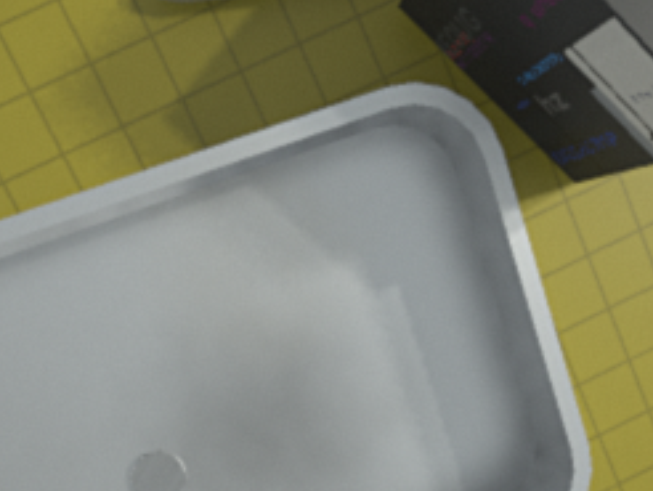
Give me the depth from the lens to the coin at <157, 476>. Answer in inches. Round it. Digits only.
9
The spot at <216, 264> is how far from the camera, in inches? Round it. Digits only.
9
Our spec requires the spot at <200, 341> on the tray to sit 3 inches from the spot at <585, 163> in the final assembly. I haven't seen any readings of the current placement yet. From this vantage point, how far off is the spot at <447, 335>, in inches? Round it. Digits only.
9
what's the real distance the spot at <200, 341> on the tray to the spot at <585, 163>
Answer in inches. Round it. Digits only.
6
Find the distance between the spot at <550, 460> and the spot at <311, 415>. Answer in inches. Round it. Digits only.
4
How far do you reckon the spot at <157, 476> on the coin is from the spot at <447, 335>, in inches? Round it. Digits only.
5
